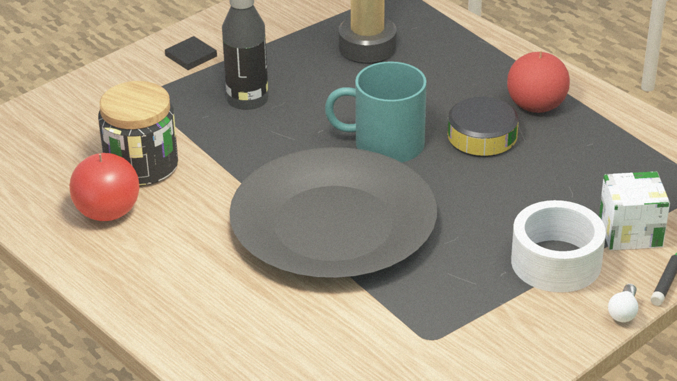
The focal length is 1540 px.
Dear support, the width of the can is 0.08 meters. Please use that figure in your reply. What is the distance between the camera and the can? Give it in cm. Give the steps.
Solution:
Actual size ≈ 8.0 cm (your figure)
Edges: (448, 126), (517, 126)
Apparent size = 517 - 448 = 69 px
Depth = focal length * actual size / apparent size = 1540 * 8.0 / 69 = 178.6 cm
